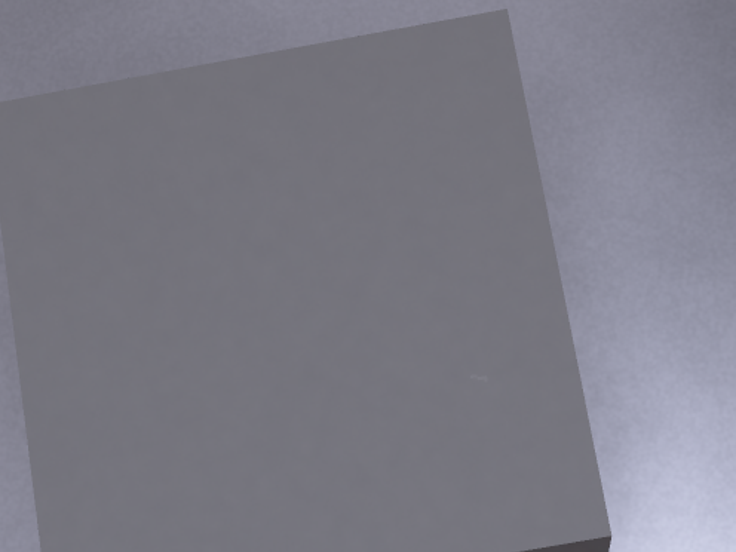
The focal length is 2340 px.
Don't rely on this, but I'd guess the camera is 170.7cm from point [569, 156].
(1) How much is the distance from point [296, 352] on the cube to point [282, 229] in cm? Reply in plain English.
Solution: Measured point to point, point [296, 352] on the cube and point [282, 229] are 1.4cm apart.
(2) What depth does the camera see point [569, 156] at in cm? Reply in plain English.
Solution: The camera is separated from point [569, 156] by 32.6cm.
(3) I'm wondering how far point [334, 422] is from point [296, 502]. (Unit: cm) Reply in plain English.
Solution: A string stretched from point [296, 502] to point [334, 422] would measure 1cm.
